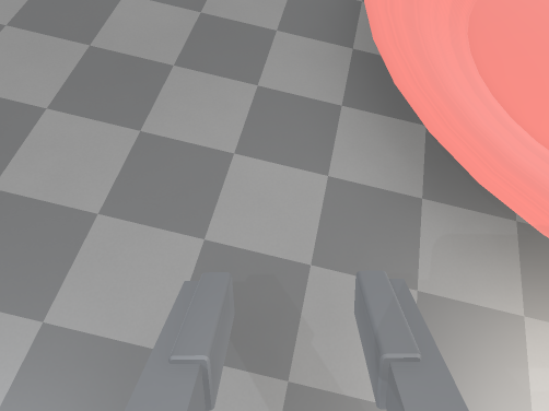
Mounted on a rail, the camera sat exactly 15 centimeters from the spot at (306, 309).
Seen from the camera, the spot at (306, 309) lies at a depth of 15 centimeters.
